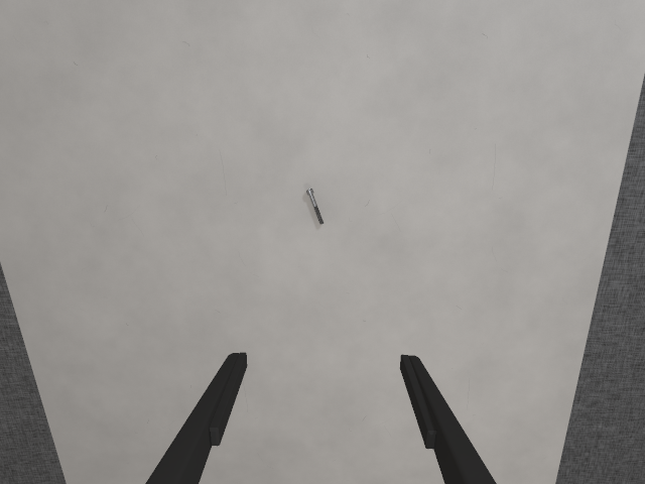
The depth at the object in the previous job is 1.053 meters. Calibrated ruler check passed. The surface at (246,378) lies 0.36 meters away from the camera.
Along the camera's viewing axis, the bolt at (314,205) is 0.304 meters out.
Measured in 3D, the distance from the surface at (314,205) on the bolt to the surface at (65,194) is 0.216 meters.
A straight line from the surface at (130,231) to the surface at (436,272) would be 0.278 meters long.
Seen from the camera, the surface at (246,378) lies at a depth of 0.36 meters.
